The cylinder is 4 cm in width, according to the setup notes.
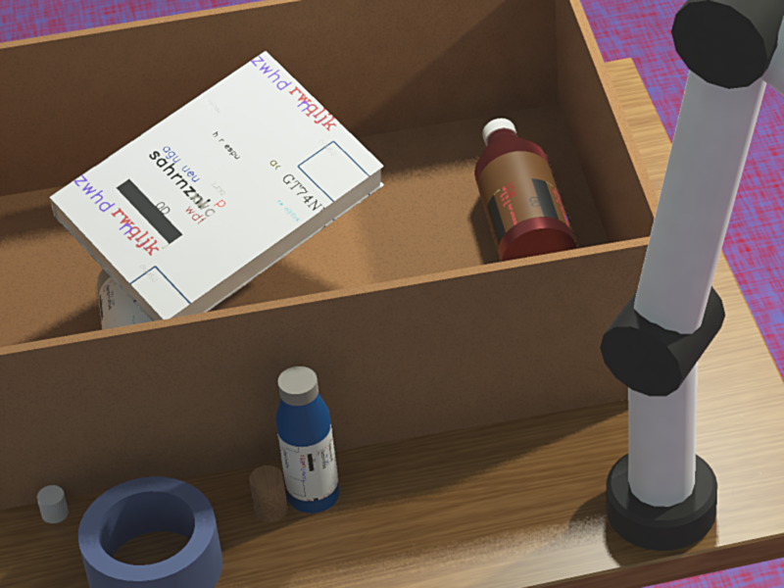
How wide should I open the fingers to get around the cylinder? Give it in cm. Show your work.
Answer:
Actual size ≈ 4.0 cm (given)
There's nothing to calculate: the width is 4.0 cm.
